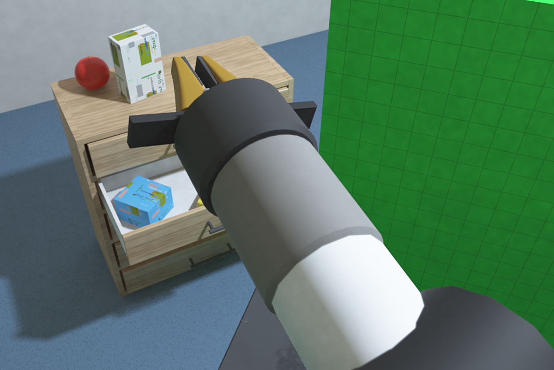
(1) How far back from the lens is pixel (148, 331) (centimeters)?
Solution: 155.6
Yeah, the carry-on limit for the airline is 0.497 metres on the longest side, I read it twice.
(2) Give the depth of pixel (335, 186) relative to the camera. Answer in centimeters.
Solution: 24.5
